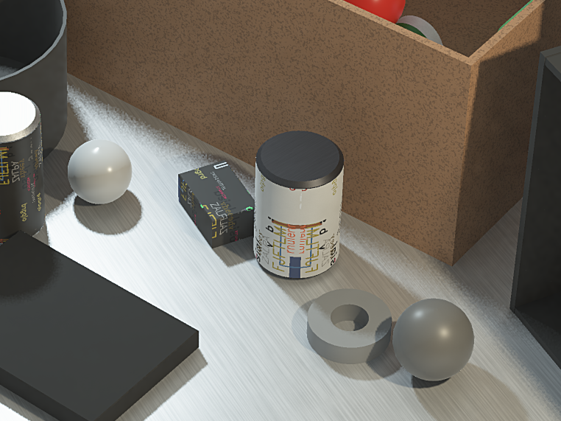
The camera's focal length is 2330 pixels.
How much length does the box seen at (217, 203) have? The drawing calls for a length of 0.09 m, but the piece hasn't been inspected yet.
approx. 0.08 m
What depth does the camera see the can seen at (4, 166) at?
approx. 1.95 m
